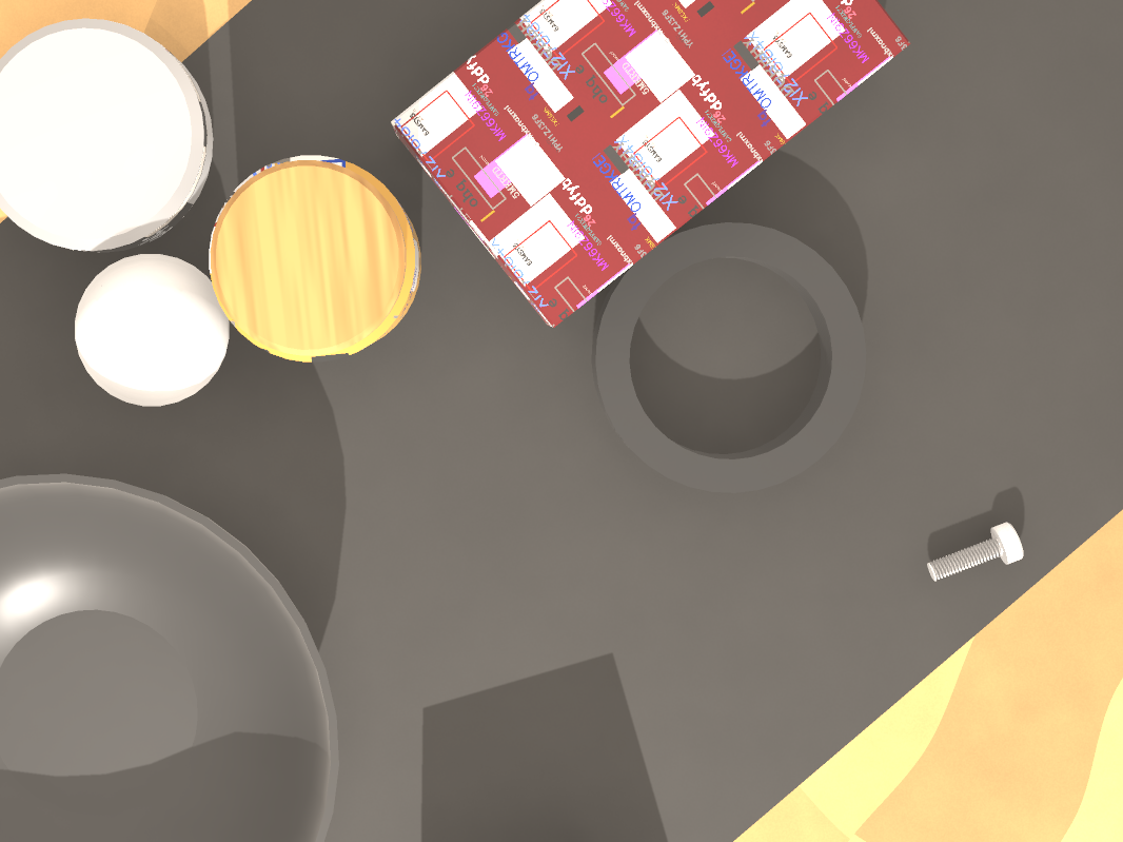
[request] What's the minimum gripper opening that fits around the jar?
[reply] approximately 0.069 m
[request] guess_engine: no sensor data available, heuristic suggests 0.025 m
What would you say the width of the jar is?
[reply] approximately 0.069 m
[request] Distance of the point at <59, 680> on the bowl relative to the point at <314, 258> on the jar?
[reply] approximately 0.228 m
